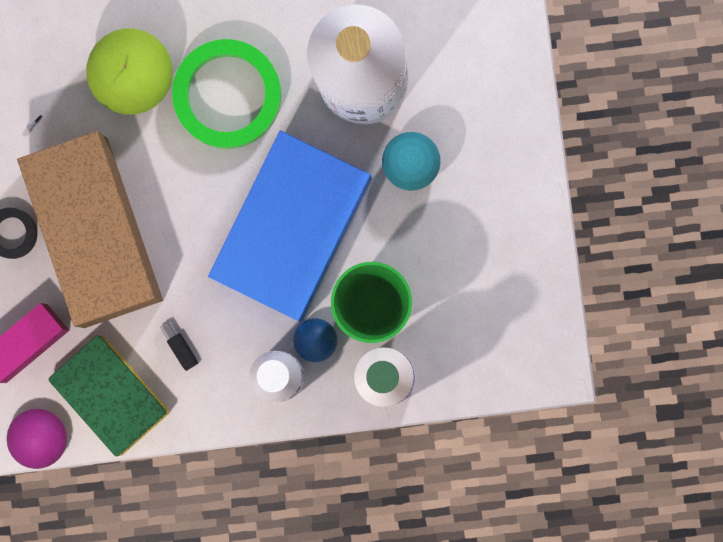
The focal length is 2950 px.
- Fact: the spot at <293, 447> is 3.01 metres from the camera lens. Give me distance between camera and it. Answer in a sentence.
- The camera sees the spot at <293, 447> at a depth of 3.01 metres.
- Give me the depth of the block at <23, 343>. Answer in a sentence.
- The range from the camera to the block at <23, 343> is 2.45 metres.
